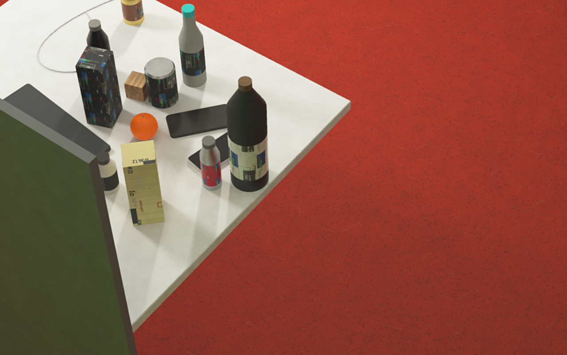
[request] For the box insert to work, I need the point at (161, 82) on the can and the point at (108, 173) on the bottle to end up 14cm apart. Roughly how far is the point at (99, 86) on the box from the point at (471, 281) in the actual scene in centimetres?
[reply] About 120cm.
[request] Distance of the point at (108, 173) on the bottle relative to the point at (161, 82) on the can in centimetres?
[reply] About 28cm.
